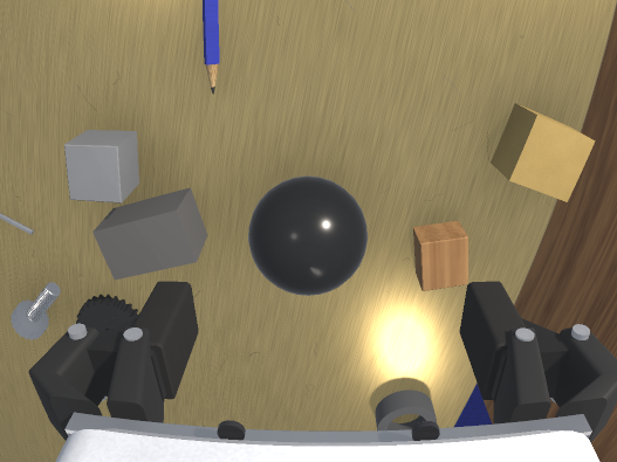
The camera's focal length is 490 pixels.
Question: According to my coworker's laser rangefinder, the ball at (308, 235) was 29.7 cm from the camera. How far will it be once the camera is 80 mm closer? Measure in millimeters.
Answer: 217

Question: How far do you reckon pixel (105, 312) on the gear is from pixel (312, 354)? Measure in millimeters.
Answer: 187

